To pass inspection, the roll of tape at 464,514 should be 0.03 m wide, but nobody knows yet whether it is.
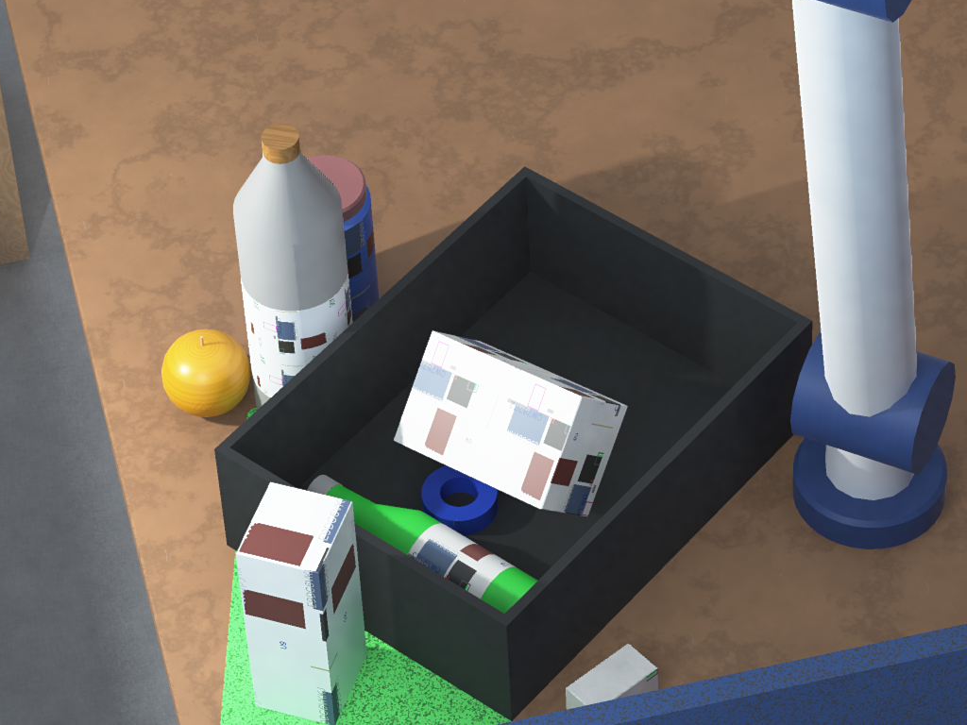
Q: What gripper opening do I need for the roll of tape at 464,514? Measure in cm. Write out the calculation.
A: Depth ≈ 338.3 cm
Endpoints: (423, 485), (494, 518)
Size in pixels = √((494 - 423)² + (518 - 485)²) = 78 px
Focal length ≈ 4120 px
Physical size = depth × size in pixels / focal length = 338.3 × 78 / 4120 = 6.4 cm
